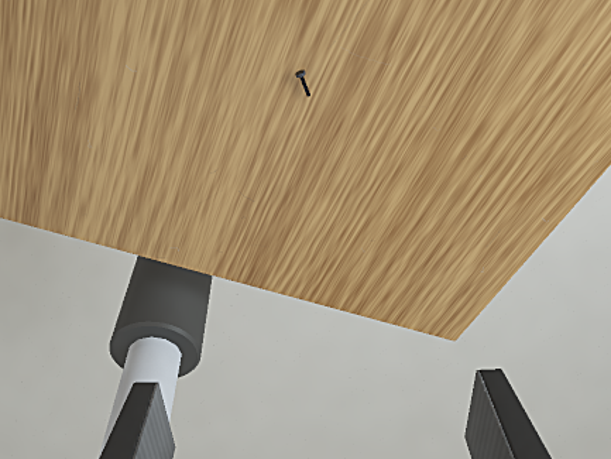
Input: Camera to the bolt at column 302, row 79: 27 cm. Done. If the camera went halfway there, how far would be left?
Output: 13.5 cm
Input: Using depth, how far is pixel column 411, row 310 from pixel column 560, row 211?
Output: about 12 cm
